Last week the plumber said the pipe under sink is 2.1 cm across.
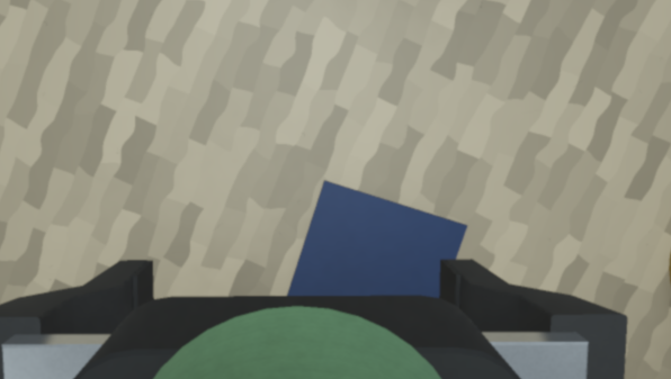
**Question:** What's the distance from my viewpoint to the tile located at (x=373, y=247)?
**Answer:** 28.3 cm.

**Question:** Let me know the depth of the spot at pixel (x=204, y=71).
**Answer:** 26.5 cm.

